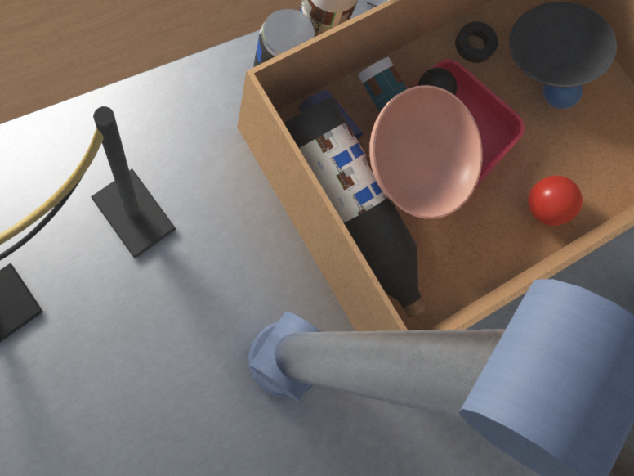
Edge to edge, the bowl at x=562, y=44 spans 0.15 m.
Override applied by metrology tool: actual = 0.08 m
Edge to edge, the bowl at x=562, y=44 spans 0.08 m.
